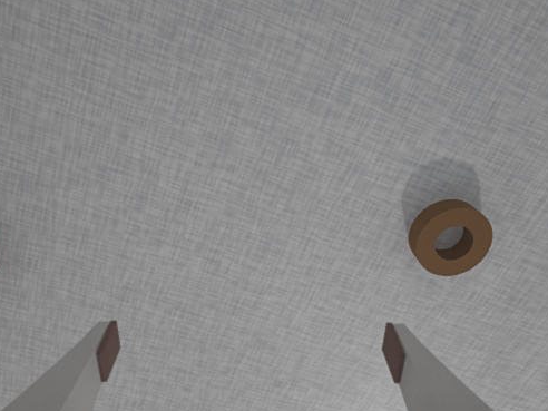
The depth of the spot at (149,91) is 33 centimetres.
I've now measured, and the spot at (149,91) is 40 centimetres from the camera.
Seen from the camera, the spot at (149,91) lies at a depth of 40 centimetres.
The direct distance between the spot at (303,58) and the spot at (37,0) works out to 23 centimetres.
